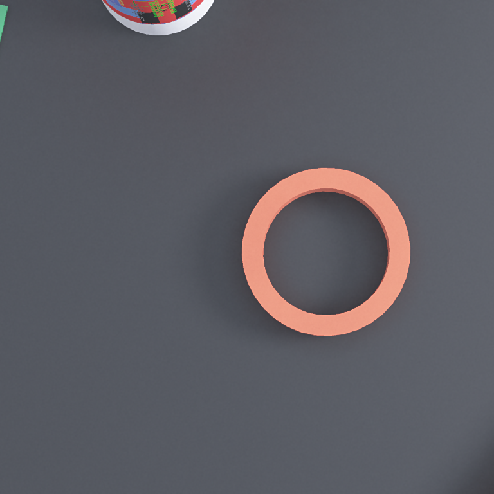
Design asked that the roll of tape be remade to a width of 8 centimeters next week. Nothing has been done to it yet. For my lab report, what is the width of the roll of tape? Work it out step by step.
Depth ≈ 116.6 cm
Opposite edges: (251, 289), (400, 214)
Apparent size = sqrt((400 - 251)^2 + (289 - 214)^2) = 167 px
Focal length ≈ 1960 px
Physical size = depth * apparent size / focal length = 116.6 * 167 / 1960 = 9.9 cm
